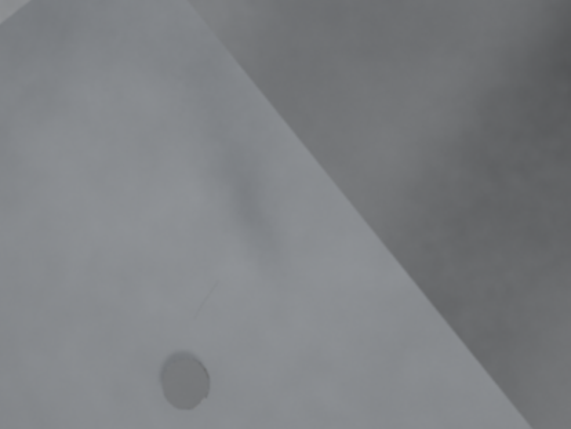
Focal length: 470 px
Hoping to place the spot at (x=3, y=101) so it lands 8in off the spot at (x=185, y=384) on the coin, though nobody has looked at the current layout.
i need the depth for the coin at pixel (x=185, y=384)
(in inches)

8.6

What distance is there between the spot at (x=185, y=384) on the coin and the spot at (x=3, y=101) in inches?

8.2

